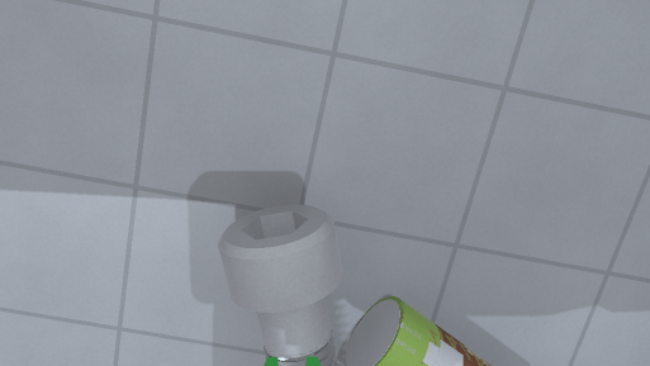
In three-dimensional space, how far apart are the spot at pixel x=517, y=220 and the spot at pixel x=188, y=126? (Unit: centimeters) Roughly 9.9 cm
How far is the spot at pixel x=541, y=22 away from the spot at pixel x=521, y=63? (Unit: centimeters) Roughly 1.2 cm
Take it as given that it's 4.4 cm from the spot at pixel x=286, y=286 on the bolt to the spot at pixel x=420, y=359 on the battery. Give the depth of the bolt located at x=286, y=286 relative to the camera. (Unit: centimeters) Roughly 13.1 cm
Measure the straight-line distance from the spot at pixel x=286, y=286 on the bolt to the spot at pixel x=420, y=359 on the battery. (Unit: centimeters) 4.4 cm
